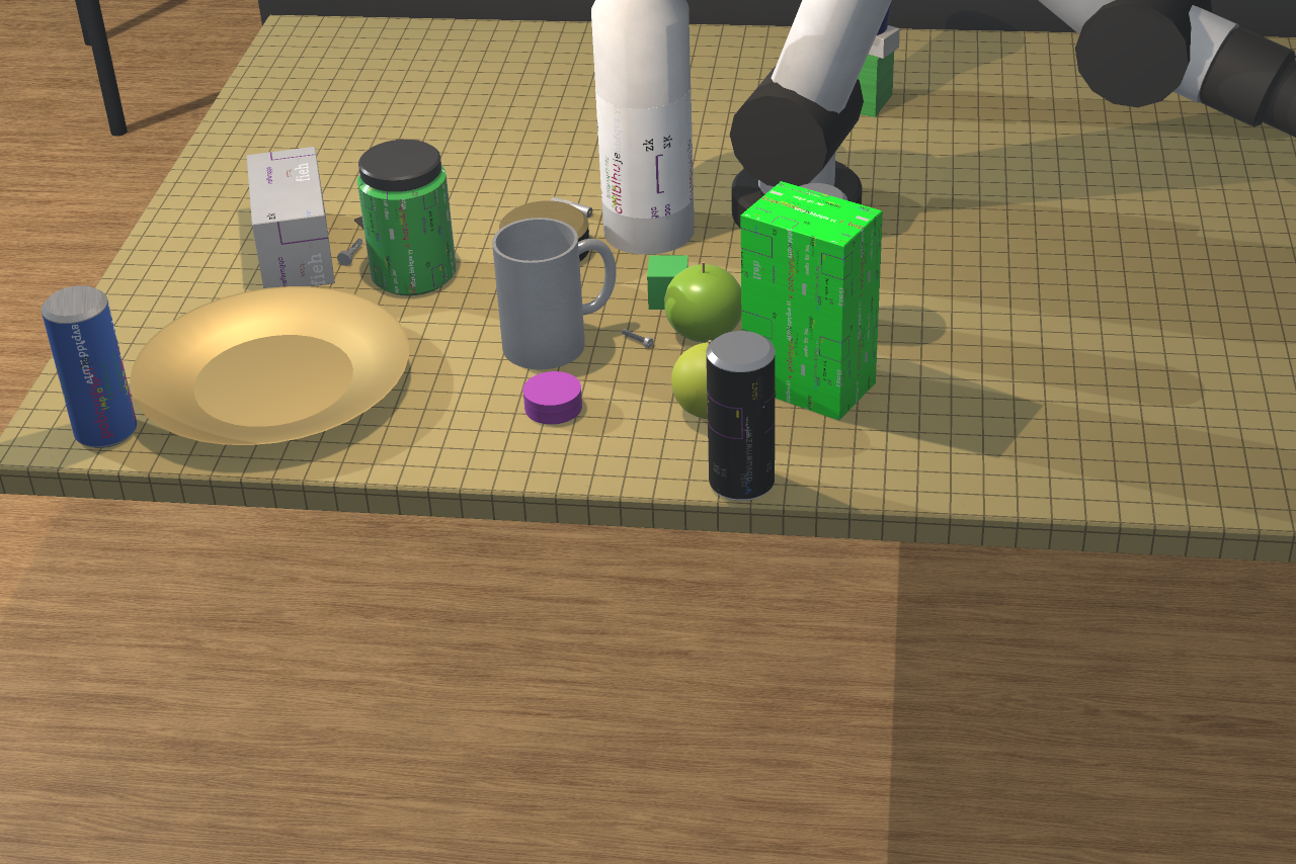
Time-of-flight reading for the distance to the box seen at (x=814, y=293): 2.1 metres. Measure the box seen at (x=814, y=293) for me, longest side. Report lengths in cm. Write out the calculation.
Depth ≈ 210.0 cm (given)
Edge pixels: (803, 406), (812, 190)
Span in pixels = sqrt((812 - 803)^2 + (406 - 190)^2) = 216 px
Focal length ≈ 1980 px
Actual span = depth * span in pixels / focal length = 210.0 * 216 / 1980 = 22.9 cm
